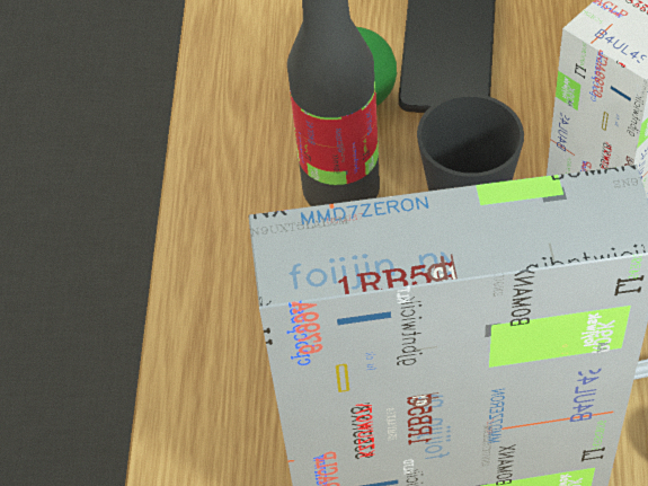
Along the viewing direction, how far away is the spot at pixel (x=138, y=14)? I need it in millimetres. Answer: 2292 mm
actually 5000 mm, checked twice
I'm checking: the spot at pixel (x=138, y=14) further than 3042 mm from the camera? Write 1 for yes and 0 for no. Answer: 1
